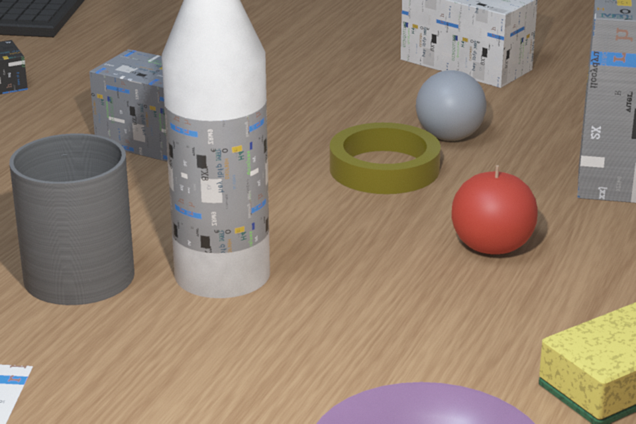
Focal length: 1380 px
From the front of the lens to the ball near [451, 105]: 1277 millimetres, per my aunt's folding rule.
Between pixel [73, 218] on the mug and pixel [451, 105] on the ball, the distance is 408 millimetres.
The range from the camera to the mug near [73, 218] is 1025 millimetres.
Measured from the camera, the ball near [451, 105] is 1277 millimetres away.
